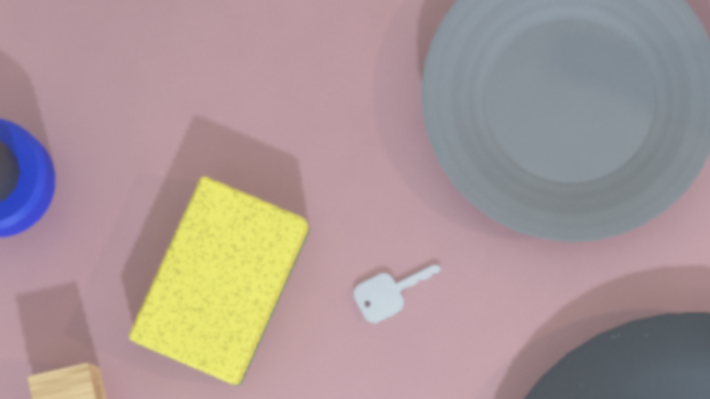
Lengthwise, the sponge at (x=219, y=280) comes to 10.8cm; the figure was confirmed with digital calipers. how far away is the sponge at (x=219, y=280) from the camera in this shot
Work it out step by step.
Real span = 10.8 cm (given)
Opposite edges: (184, 362), (256, 198)
Apparent span = √((256 − 184)² + (362 − 198)²) = 179 px
Focal length ≈ 1820 px
Depth = focal length × real span / apparent span = 1820 × 10.8 / 179 = 109.8 cm
